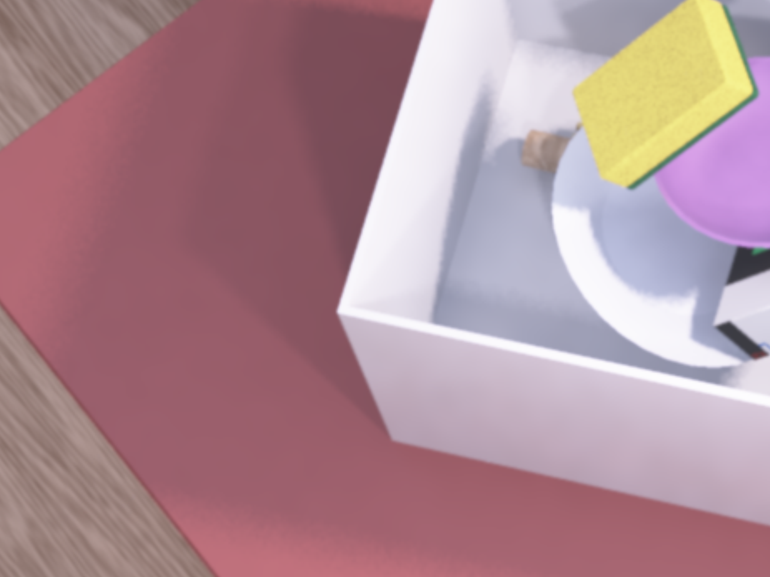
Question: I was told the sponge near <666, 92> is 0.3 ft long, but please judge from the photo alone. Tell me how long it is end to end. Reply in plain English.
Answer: around 0.4 ft

